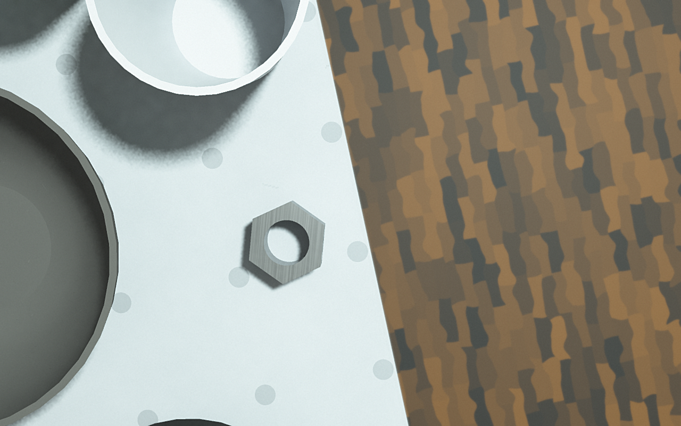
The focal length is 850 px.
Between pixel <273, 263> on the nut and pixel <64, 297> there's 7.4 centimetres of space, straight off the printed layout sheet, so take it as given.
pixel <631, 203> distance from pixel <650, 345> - 14.8 centimetres
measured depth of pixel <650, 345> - 87.9 centimetres
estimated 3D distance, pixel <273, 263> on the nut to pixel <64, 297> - 7.4 centimetres
